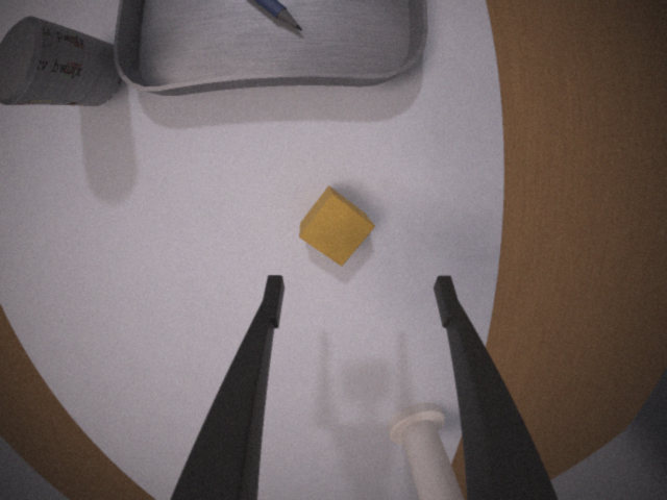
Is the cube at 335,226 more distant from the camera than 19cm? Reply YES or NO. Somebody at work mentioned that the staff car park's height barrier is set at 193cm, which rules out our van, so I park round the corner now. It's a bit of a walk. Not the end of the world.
YES
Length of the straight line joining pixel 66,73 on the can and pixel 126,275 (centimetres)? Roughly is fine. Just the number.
22
